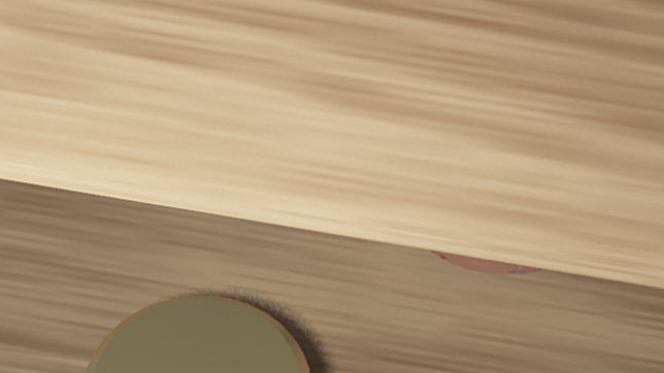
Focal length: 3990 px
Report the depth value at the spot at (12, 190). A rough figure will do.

1.6 m

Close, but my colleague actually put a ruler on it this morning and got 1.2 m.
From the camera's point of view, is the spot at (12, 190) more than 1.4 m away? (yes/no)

No

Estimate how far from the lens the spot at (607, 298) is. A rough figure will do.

1.2 m

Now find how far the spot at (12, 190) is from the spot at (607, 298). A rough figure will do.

0.2 m

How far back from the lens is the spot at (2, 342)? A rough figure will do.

1.2 m

